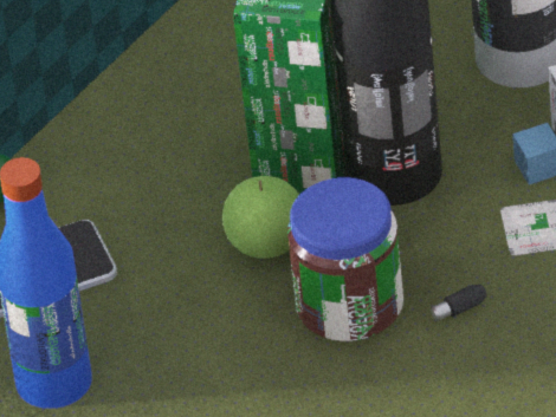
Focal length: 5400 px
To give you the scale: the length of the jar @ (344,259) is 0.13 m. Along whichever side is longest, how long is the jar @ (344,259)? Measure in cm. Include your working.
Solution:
Physical size = 13.0 cm, as given
There's nothing to calculate: the length is 13.0 cm.
